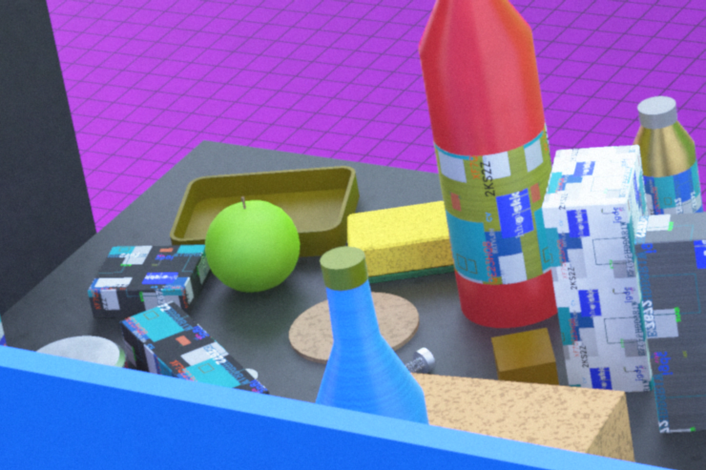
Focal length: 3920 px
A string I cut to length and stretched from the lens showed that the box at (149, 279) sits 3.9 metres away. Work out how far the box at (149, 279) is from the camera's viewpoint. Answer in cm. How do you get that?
Distance ≈ 390.0 cm (your figure)
There's nothing to calculate: the depth is 390.0 cm.
